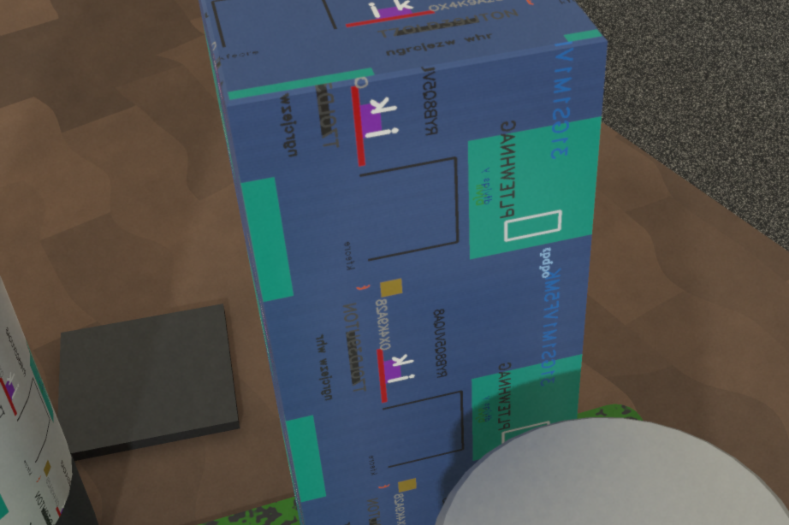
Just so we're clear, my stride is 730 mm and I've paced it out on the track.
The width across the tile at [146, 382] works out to 67 mm.
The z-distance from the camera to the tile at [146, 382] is 429 mm.
